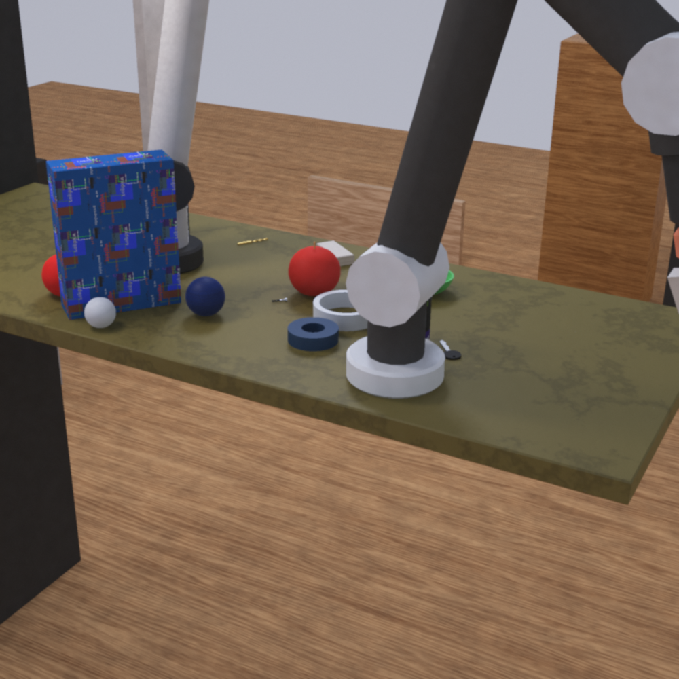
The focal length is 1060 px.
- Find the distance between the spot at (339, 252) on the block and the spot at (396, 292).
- 480 millimetres.
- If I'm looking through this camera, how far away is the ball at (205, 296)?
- 1489 millimetres.
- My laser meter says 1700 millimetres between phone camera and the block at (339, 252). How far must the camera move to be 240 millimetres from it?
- 1460 millimetres.
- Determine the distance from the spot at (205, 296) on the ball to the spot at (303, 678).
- 1002 millimetres.
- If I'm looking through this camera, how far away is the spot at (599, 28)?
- 1044 millimetres.
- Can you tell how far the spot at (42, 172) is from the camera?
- 4605 millimetres.
